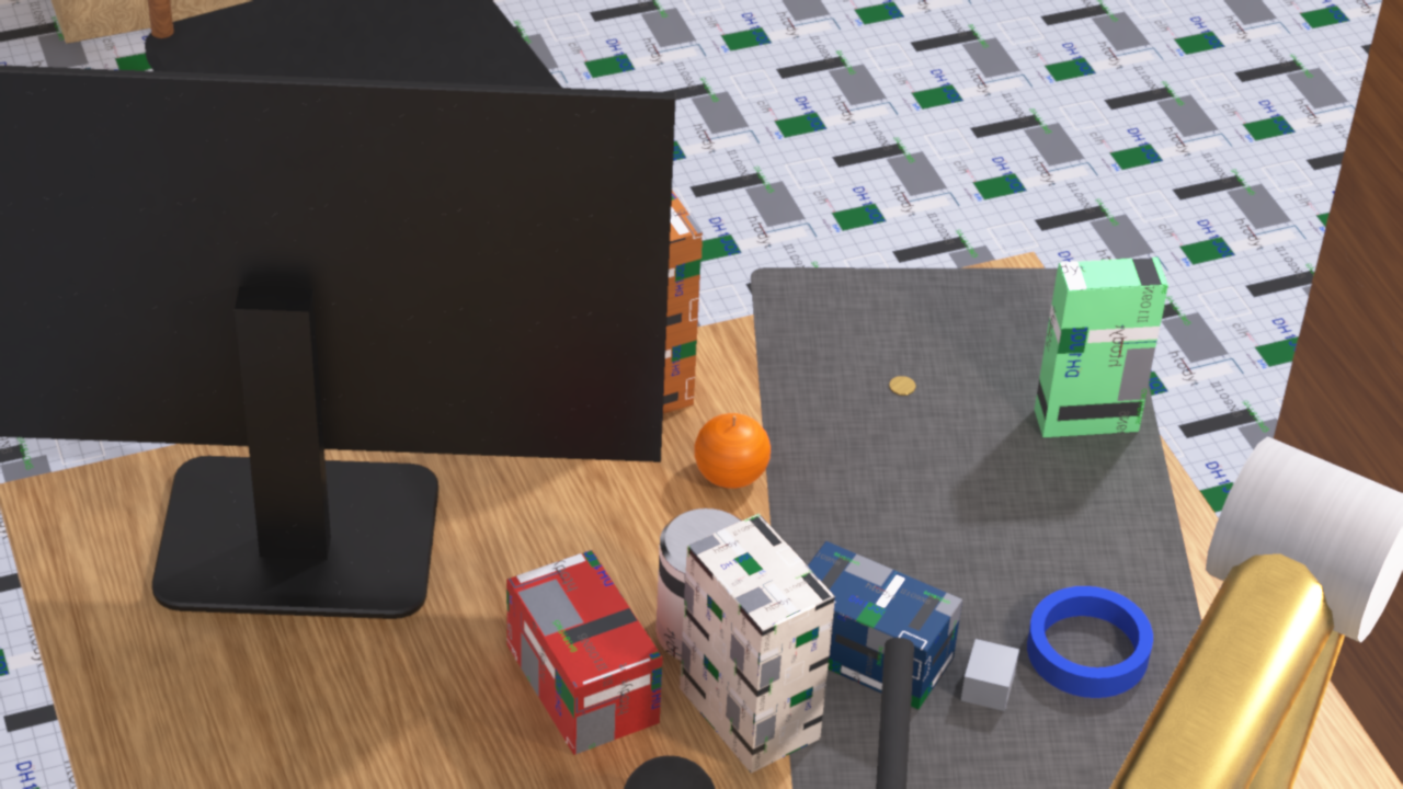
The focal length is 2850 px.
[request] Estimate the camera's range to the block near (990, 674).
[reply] 2.22m.
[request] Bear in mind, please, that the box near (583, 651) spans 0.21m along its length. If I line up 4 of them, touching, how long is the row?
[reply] Going by the figure you gave, it's 0.84m.
